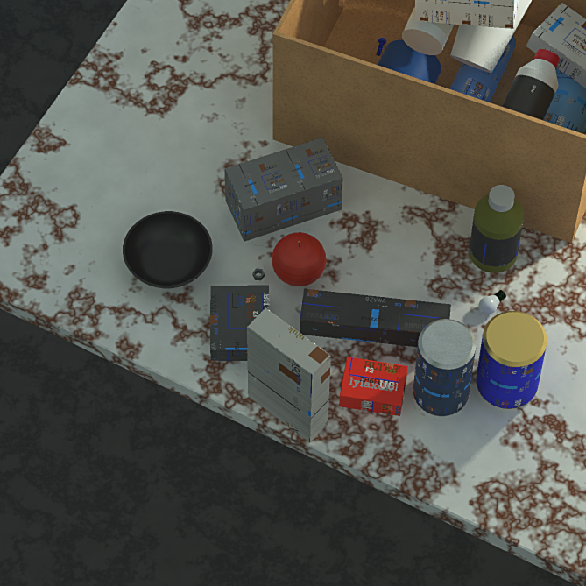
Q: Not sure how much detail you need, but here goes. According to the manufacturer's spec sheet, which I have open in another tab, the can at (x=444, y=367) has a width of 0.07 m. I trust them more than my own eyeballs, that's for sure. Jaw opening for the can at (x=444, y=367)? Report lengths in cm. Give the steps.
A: Real span: about 7.0 cm (from the question)
So the width is 7.0 cm.
